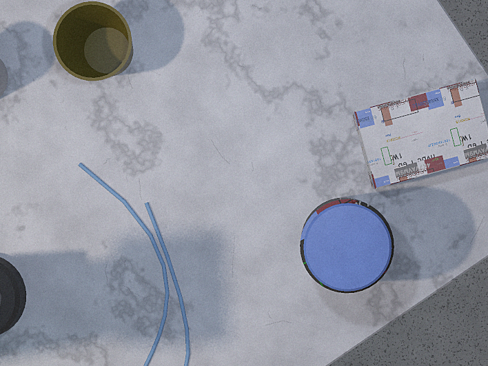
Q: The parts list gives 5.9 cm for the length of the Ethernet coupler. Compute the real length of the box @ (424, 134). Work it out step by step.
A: Distance ≈ 117.4 cm
Edge pixels: (361, 150), (485, 117)
Span in the image = √((485 − 361)² + (150 − 117)²) = 128 px
Focal length ≈ 1260 px
Physical span = distance × span in the image / focal length = 117.4 × 128 / 1260 = 11.9 cm
